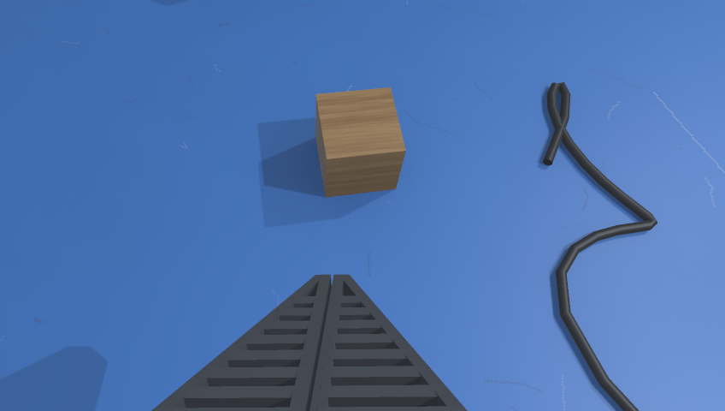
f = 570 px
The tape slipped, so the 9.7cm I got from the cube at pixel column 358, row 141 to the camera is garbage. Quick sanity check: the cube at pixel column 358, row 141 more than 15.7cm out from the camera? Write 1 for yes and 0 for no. 1
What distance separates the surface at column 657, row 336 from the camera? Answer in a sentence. The surface at column 657, row 336 is at a depth of 21.4cm.
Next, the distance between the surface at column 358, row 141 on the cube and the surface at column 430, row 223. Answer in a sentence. A string stretched from the surface at column 358, row 141 on the cube to the surface at column 430, row 223 would measure 4.7cm.
